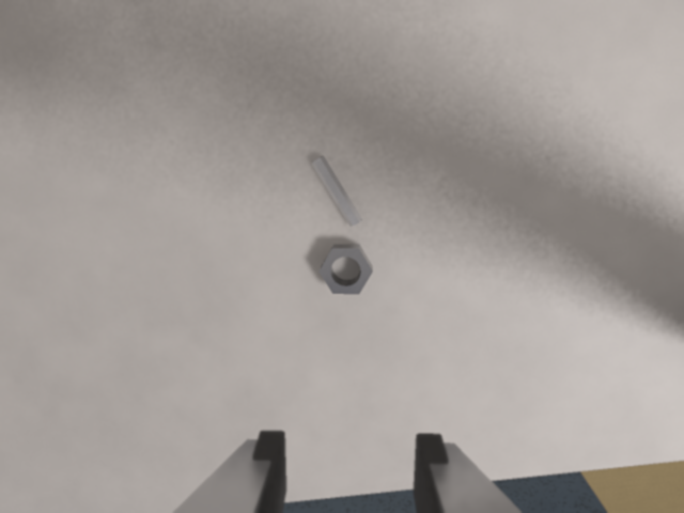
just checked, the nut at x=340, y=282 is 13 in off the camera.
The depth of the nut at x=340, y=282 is 13 in.
